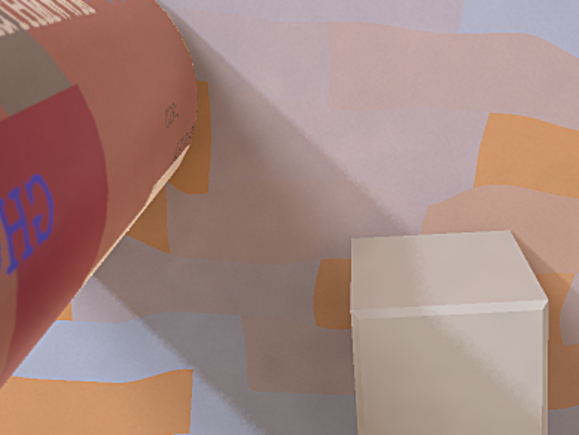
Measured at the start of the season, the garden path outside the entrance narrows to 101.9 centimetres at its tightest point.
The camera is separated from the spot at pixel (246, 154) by 17.9 centimetres.
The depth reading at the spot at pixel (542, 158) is 17.5 centimetres.
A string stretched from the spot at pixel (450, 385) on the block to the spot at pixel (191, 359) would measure 6.8 centimetres.
